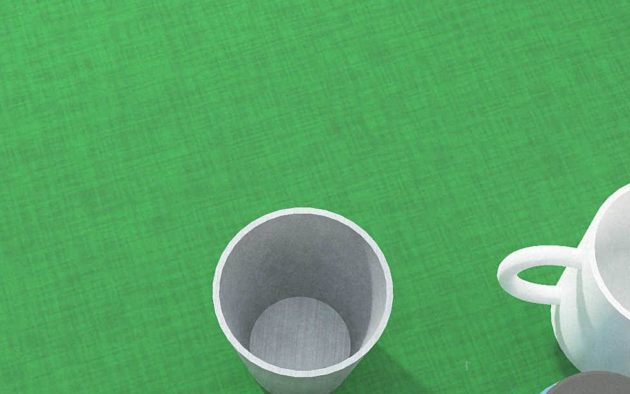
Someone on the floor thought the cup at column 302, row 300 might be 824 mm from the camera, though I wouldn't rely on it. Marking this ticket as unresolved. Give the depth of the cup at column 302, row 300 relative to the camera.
~696 mm.
